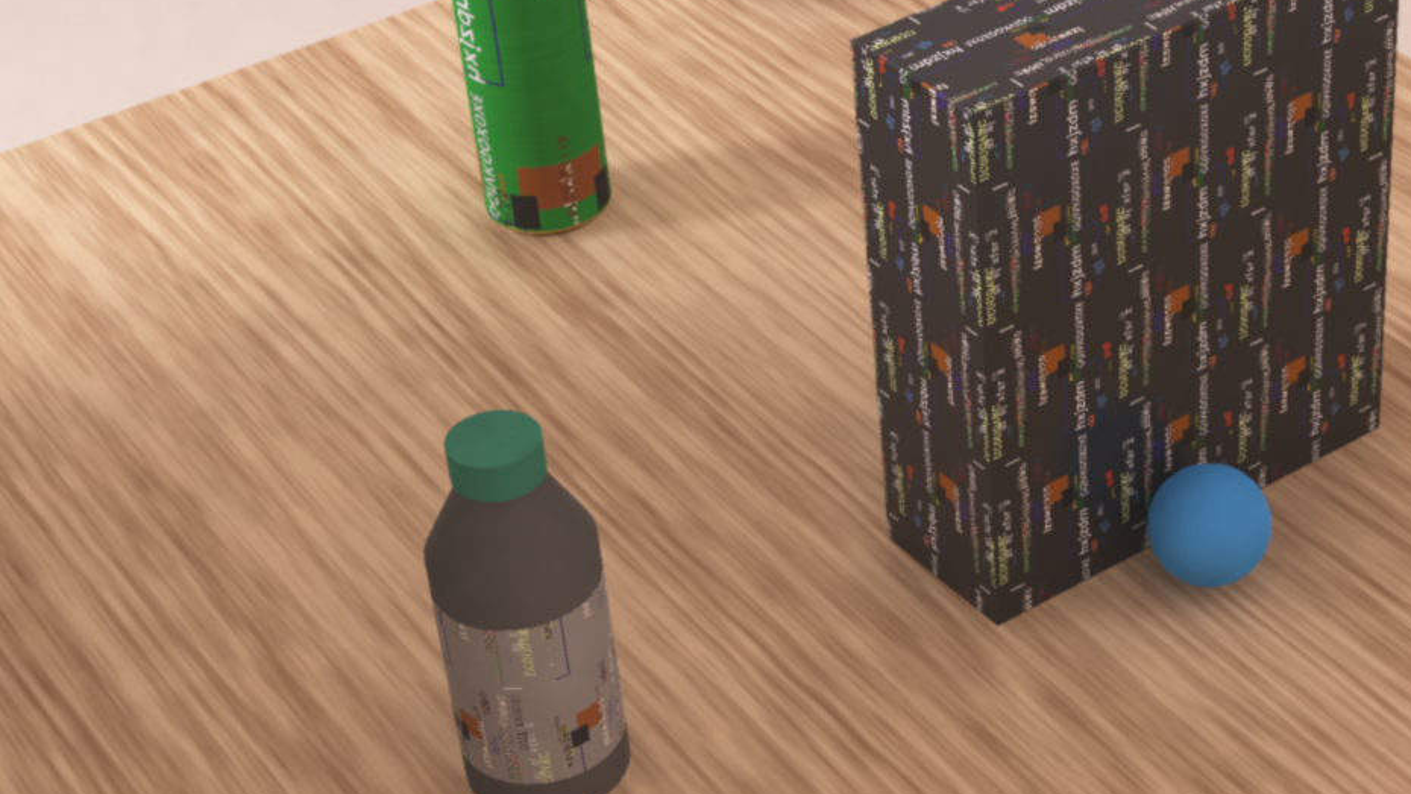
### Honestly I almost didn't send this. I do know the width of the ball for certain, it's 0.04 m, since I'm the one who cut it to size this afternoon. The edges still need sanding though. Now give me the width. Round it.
0.04 m

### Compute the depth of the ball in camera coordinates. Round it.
about 0.99 m

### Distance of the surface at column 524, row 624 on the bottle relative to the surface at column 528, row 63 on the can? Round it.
about 0.33 m

